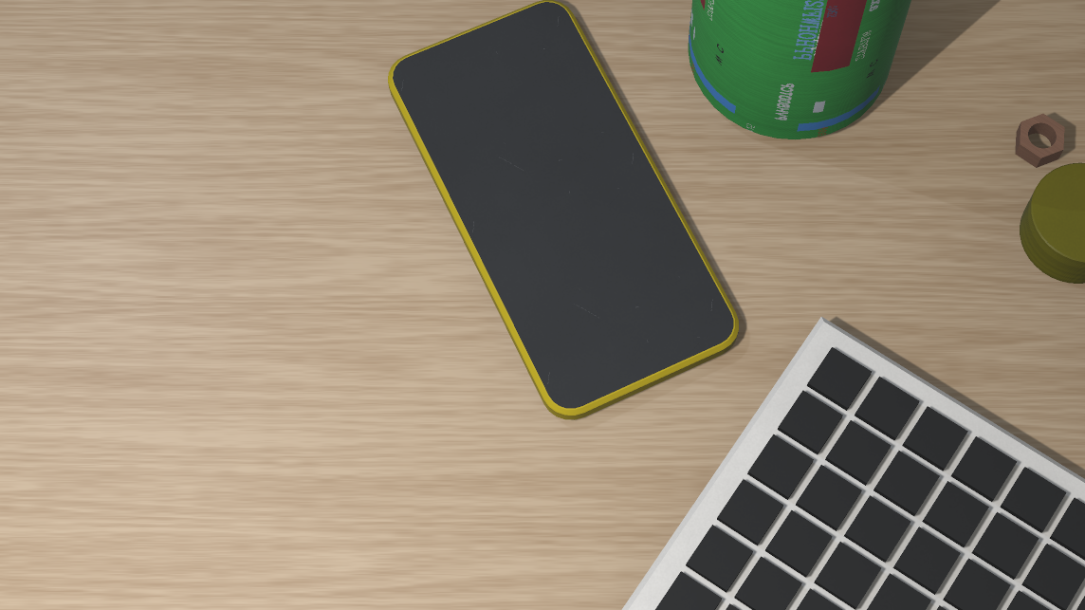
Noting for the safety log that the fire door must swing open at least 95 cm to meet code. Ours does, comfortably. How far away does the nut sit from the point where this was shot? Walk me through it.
Real span ≈ 1.8 cm
Edges: (1018, 127), (1061, 154)
Span in pixels = √((1061 − 1018)² + (154 − 127)²) = 51 px
Focal length ≈ 1920 px
Depth = focal length × real span ÷ span in pixels = 1920 × 1.8 ÷ 51 = 67.8 cm
